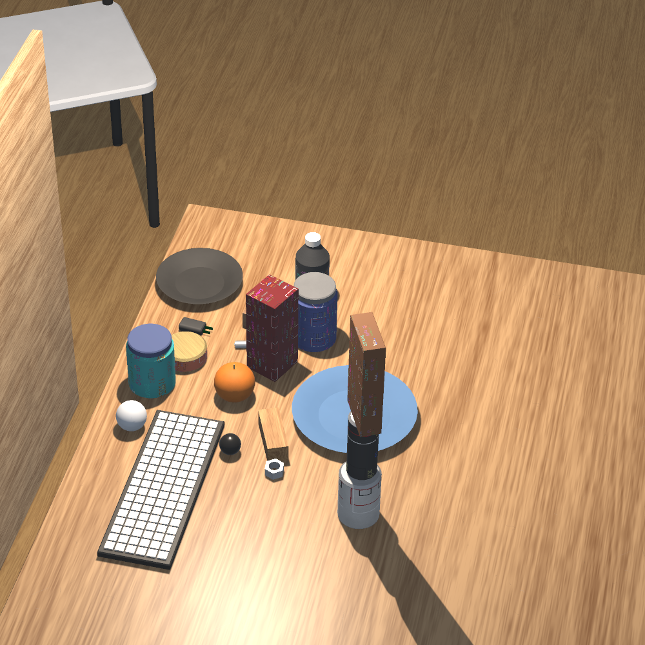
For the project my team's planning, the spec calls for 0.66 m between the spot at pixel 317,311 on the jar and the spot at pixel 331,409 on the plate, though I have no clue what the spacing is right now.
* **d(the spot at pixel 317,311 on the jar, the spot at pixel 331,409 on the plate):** 0.19 m.
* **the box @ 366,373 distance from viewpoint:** 2.94 m.
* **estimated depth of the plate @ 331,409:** 3.43 m.
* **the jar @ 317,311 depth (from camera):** 3.47 m.
